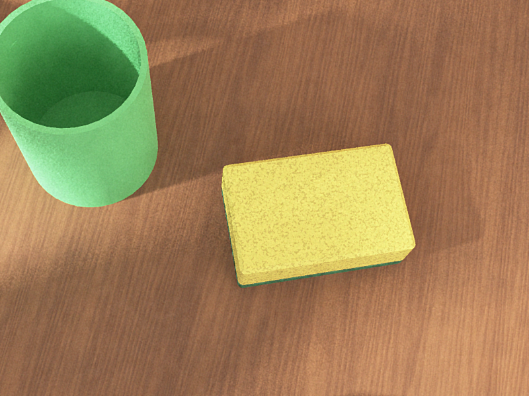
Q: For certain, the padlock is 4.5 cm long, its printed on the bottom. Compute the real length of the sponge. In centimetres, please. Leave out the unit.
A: 9.3
